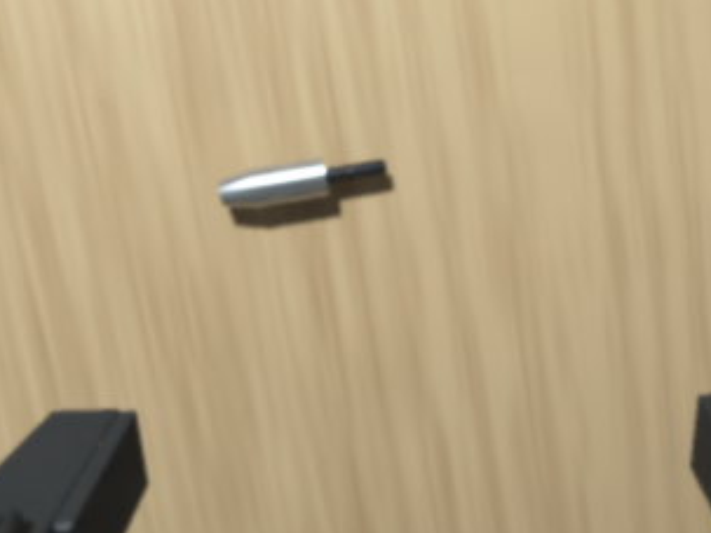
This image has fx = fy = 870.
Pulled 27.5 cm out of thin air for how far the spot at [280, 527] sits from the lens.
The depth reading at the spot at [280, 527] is 21.9 cm.
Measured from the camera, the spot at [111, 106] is 20.2 cm away.
